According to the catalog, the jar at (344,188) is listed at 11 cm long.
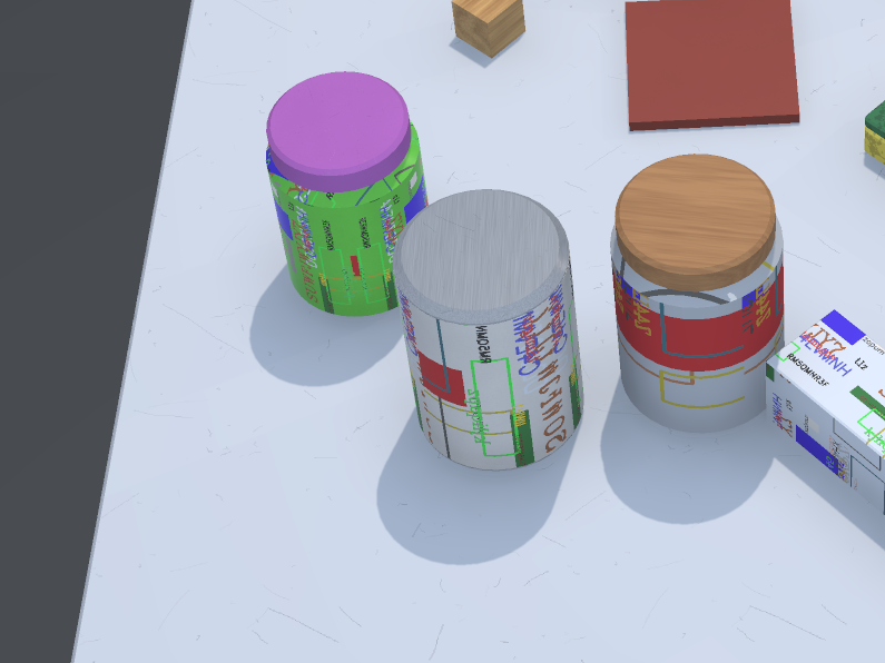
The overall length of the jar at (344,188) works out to 11 cm.
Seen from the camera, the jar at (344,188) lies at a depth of 126 cm.
